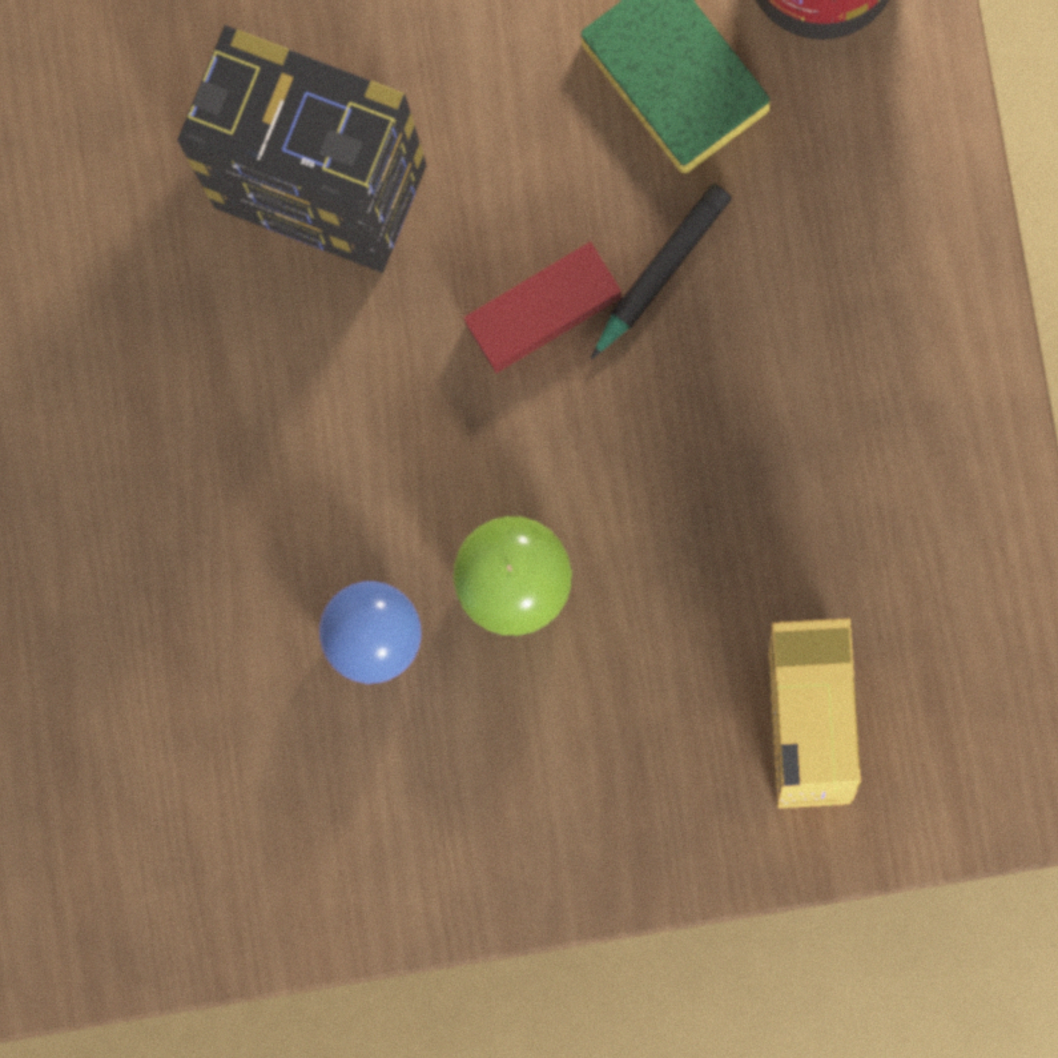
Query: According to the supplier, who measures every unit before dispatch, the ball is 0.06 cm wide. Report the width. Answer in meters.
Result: That 0.06 cm doesn't fit this picture. I'd estimate 0.06m.
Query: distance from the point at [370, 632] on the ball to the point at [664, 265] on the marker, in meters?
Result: ~0.27m
